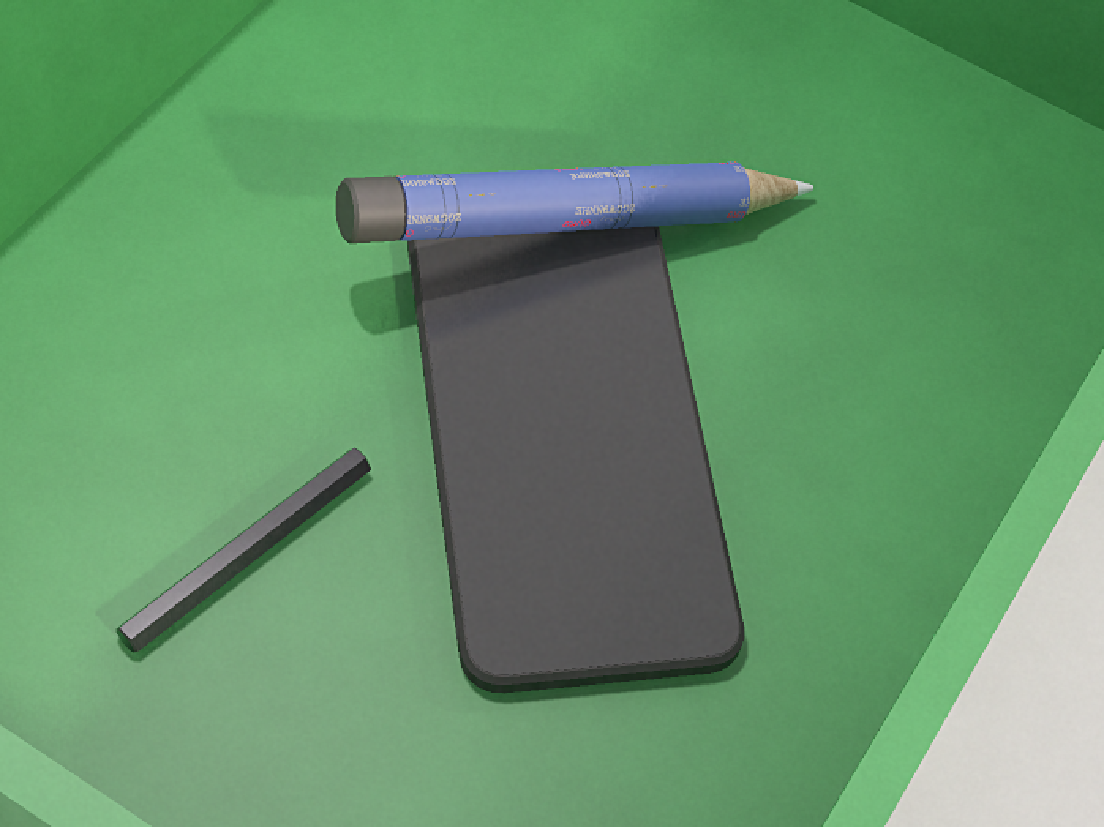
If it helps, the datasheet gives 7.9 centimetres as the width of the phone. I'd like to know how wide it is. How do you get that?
True span = 7.9 cm (given)
Answer: 7.9 cm
